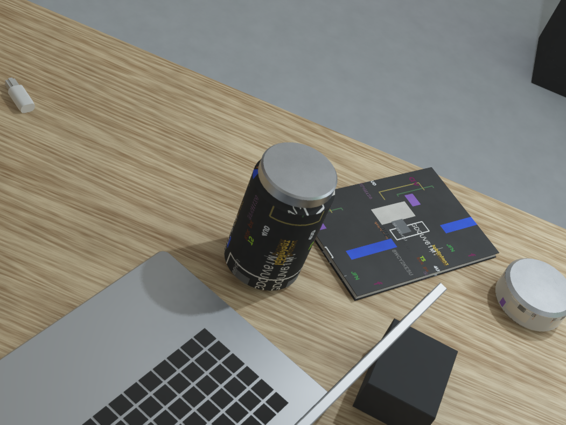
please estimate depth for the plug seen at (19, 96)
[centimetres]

108.1 cm

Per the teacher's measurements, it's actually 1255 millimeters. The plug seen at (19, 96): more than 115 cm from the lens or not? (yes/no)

yes

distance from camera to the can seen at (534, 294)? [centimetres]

124.1 cm

